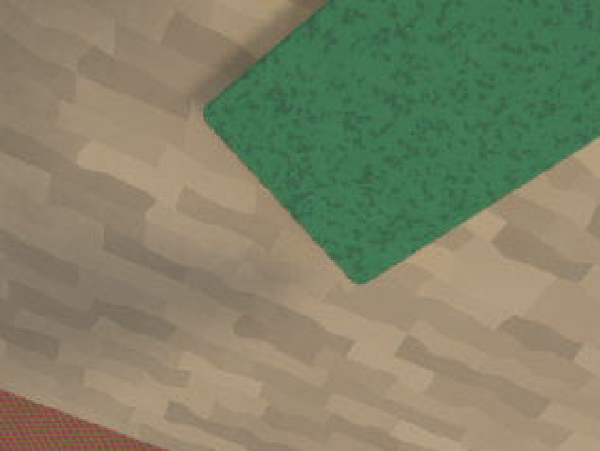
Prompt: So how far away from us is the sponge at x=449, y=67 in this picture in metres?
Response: 0.128

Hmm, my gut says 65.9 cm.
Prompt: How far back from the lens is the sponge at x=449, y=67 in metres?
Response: 0.128

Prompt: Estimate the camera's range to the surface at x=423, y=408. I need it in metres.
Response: 0.215

